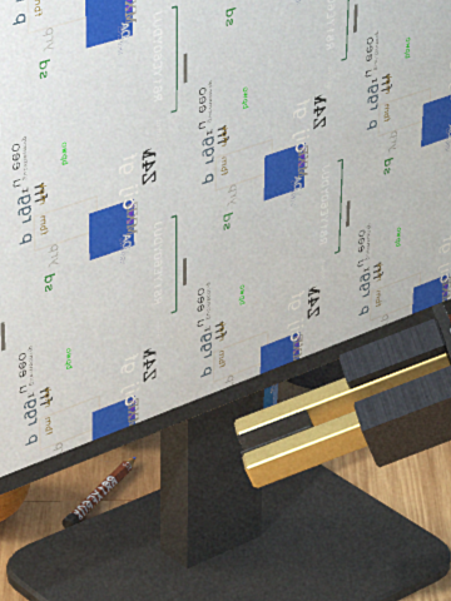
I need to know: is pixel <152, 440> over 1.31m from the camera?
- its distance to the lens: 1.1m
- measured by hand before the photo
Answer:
no
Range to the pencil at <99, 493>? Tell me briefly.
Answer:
The pencil at <99, 493> sits 1.05m from the camera.
